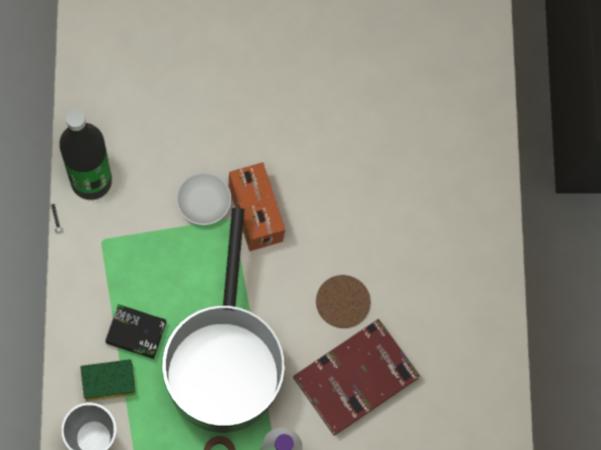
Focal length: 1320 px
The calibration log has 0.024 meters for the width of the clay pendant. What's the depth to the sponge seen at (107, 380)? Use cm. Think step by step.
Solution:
Actual size ≈ 6.1 cm
Edge pixels: (105, 362), (110, 397)
Size in pixels = √((110 - 105)² + (397 - 362)²) = 35 px
Depth = focal length × actual size / size in pixels = 1320 × 6.1 / 35 = 230.1 cm
